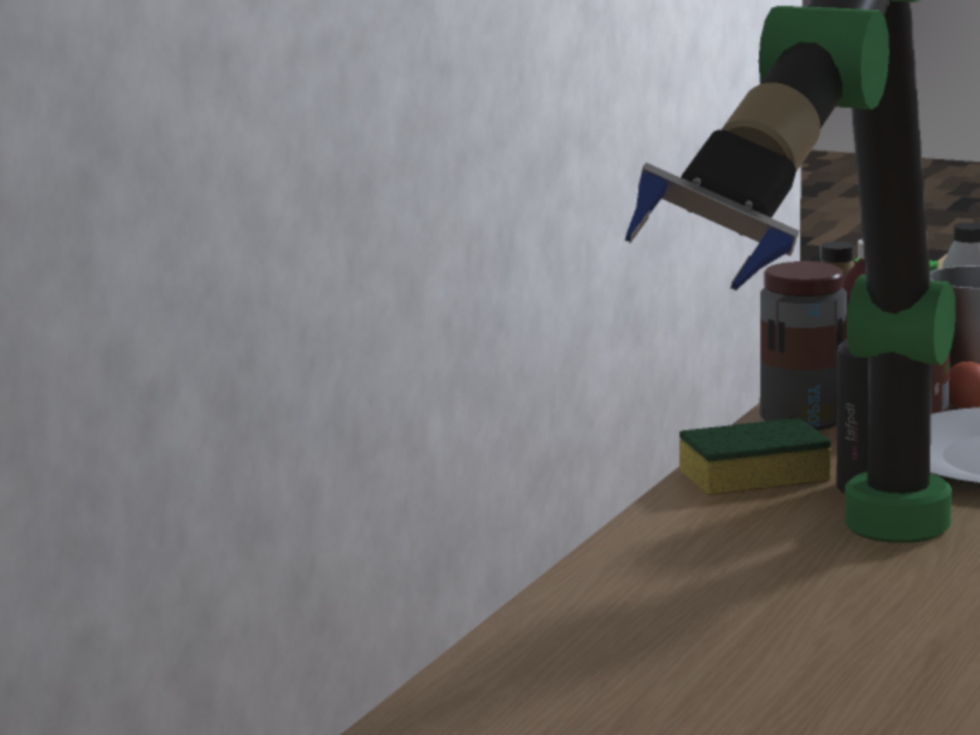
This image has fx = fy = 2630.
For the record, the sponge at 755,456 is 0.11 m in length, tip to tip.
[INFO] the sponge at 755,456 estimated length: 0.11 m
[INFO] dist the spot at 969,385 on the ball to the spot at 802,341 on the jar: 0.15 m
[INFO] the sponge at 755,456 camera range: 1.9 m
